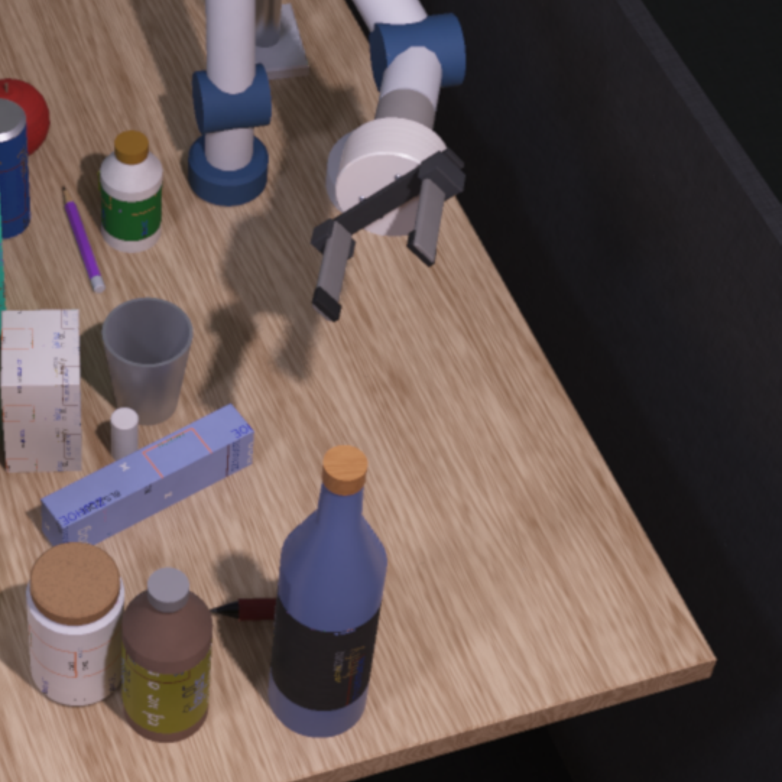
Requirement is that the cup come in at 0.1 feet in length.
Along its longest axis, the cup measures 0.3 feet.
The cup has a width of 0.2 feet.
